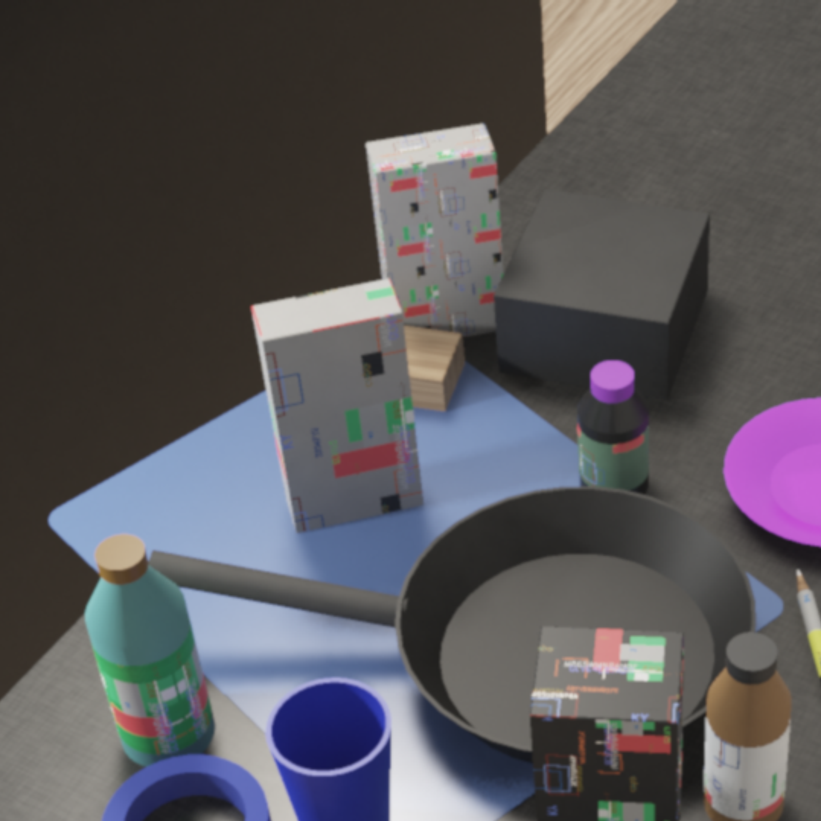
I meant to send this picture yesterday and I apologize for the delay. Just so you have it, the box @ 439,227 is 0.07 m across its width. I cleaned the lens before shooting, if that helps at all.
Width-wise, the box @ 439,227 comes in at 0.07 m.
